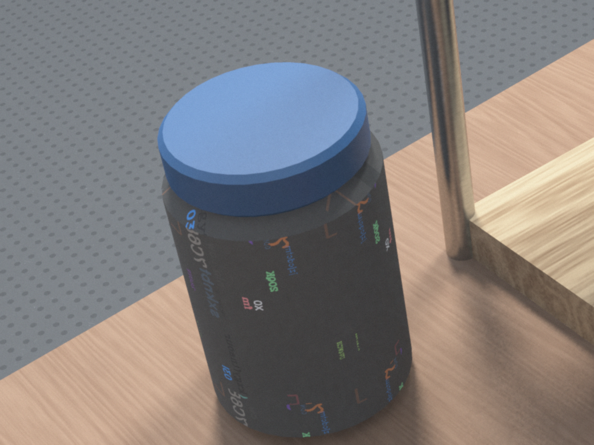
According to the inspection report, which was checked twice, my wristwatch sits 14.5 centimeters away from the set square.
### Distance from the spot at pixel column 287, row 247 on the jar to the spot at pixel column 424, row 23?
9.9 centimeters

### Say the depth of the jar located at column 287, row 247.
40.2 centimeters

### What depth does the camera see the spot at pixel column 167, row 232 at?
160.7 centimeters

